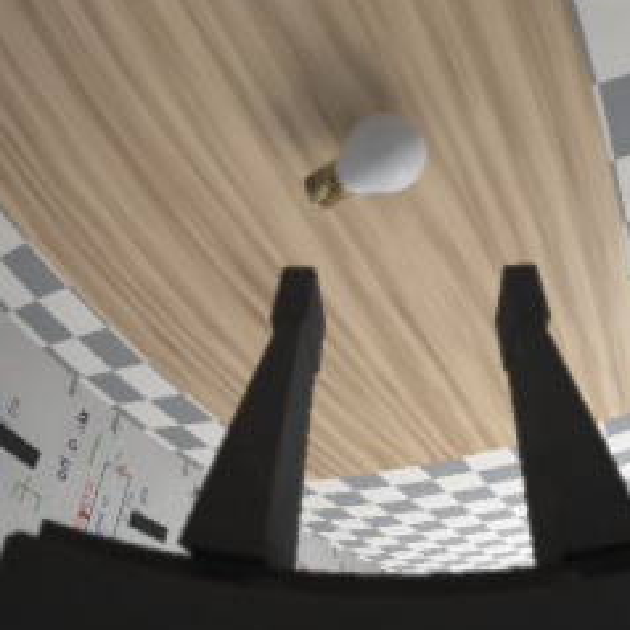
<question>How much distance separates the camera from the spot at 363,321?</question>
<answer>Approximately 20.9 centimetres.</answer>
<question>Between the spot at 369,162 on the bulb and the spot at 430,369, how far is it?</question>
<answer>Approximately 12.6 centimetres.</answer>
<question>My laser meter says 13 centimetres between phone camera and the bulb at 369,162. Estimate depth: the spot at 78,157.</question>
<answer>Approximately 17.1 centimetres.</answer>
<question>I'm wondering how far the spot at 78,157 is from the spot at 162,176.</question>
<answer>Approximately 3.6 centimetres.</answer>
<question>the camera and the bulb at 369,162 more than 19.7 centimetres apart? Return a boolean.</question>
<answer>False</answer>
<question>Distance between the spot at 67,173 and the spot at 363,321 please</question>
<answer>Approximately 13.3 centimetres.</answer>
